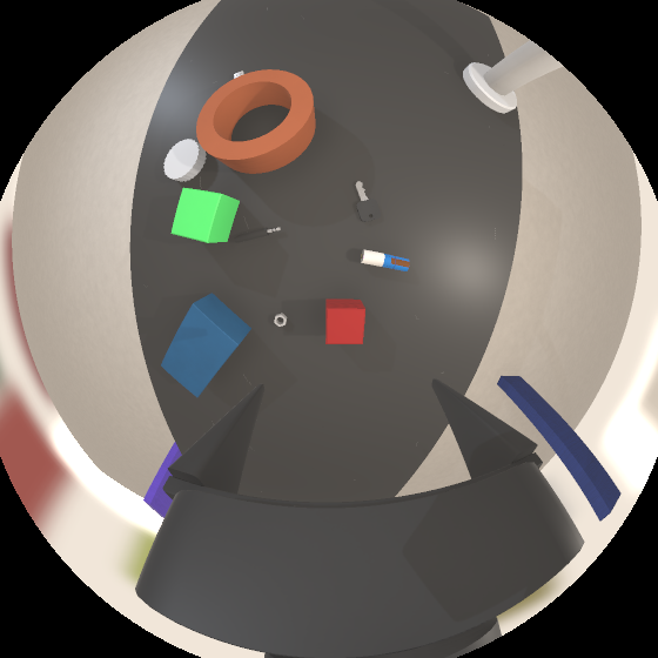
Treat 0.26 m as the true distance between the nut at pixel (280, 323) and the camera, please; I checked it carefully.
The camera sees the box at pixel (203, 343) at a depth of 0.22 m.
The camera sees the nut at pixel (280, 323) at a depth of 0.26 m.
